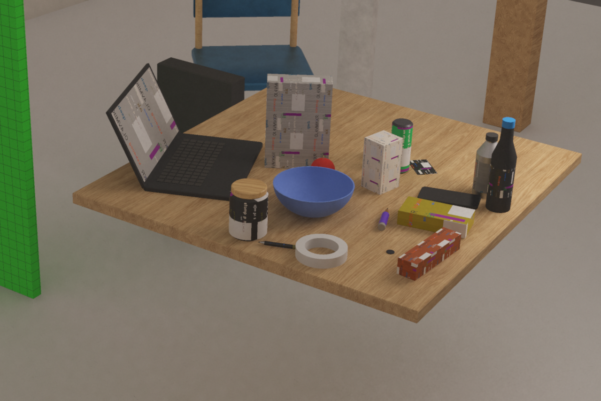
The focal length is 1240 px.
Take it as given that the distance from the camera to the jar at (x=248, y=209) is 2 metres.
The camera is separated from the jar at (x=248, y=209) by 2 metres.
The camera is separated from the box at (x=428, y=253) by 1.96 metres.
